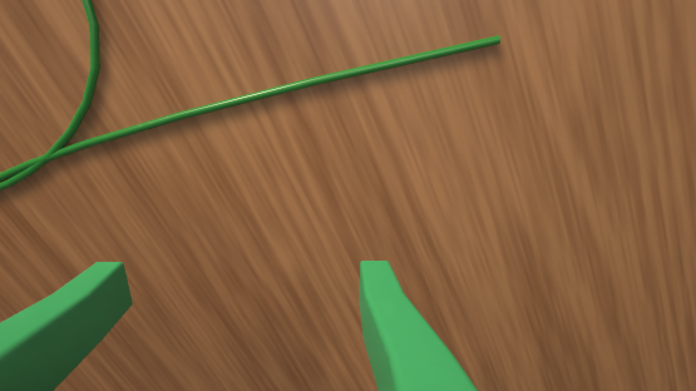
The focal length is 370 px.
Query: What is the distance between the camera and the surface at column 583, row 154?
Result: 192 millimeters
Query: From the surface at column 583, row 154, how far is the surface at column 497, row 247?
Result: 64 millimeters
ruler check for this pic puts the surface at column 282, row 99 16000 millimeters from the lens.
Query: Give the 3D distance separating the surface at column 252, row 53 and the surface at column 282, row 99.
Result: 24 millimeters
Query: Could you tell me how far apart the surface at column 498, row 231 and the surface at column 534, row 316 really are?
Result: 65 millimeters
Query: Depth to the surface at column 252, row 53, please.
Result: 164 millimeters
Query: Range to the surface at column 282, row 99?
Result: Roughly 172 millimeters. The 16000 millimeters figure must have the wrong number or unit.
